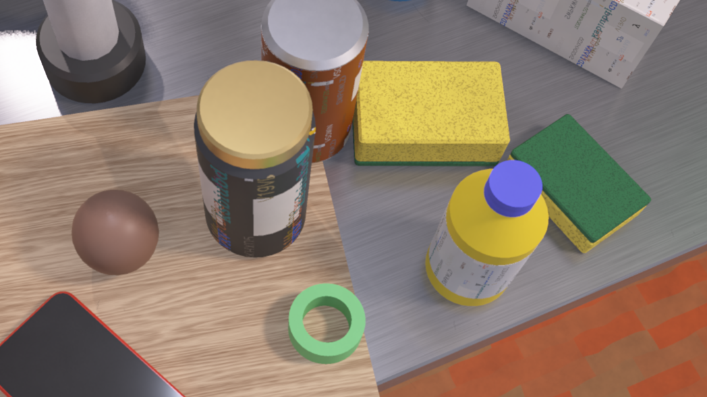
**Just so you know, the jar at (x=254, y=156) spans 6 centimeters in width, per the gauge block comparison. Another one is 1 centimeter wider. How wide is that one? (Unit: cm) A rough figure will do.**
7 centimeters.

